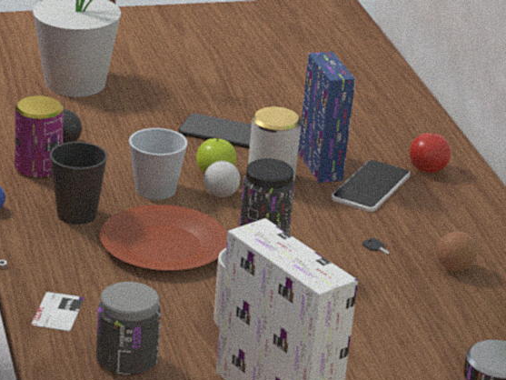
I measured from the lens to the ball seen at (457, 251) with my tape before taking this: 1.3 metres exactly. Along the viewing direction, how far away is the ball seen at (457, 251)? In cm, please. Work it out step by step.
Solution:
Depth = 130.0 cm, as given
No estimate is needed, so the answer is 130.0 cm.
